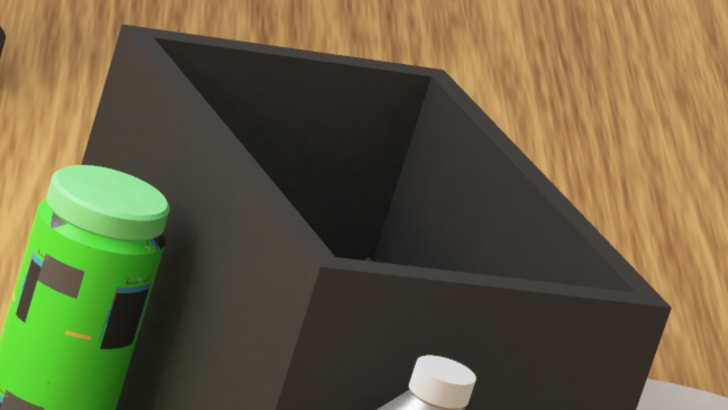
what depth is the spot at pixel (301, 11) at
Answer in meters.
about 2.96m

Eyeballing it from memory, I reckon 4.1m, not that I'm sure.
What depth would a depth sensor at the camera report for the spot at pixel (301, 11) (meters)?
about 2.96m

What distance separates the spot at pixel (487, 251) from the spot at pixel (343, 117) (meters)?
about 0.13m

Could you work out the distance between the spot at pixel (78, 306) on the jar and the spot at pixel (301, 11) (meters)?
about 0.85m

